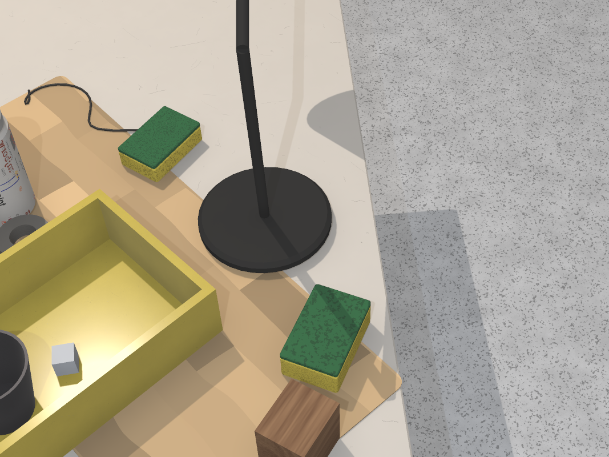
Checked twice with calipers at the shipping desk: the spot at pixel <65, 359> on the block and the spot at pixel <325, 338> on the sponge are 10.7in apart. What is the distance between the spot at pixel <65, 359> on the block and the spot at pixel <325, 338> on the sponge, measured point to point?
10.7in.
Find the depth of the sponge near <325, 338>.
About 39.5in.
